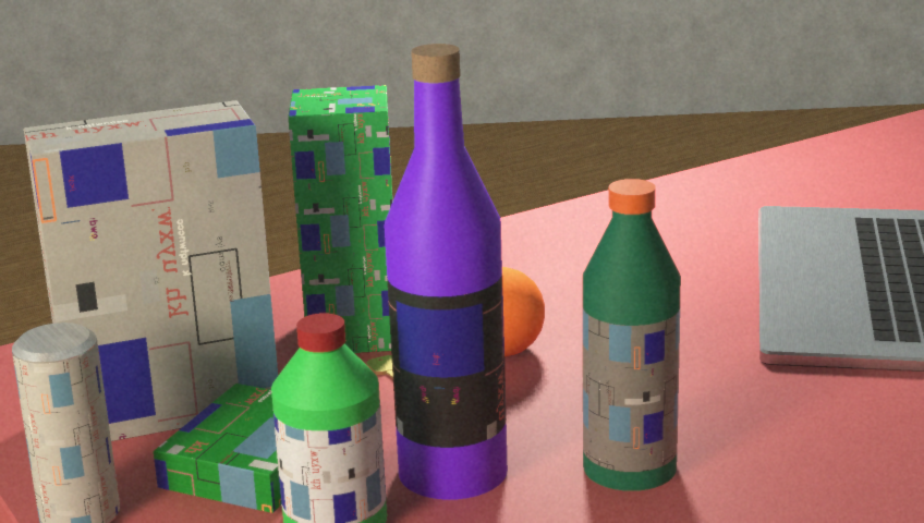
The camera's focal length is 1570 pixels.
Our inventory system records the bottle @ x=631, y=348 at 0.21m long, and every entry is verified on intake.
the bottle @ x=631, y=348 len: 0.21m
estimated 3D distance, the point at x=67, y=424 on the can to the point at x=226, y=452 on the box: 0.12m
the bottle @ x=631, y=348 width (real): 0.06m
